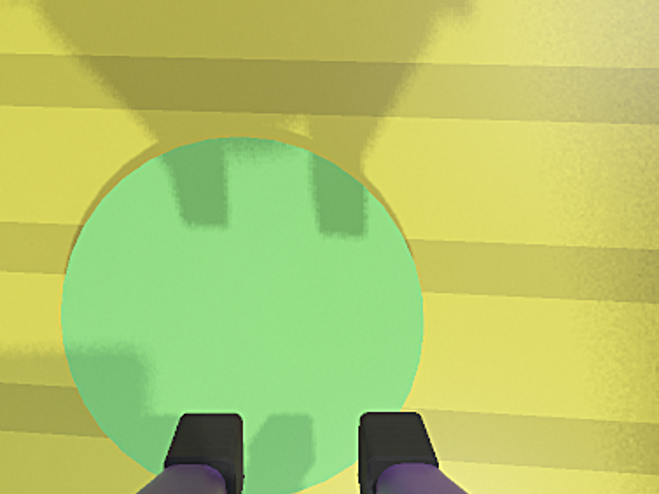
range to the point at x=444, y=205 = 157 mm
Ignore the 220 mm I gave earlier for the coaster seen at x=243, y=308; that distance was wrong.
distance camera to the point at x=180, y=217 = 155 mm
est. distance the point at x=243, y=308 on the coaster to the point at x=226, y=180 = 30 mm
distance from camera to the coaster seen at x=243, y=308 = 156 mm
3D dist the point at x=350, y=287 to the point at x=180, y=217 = 42 mm
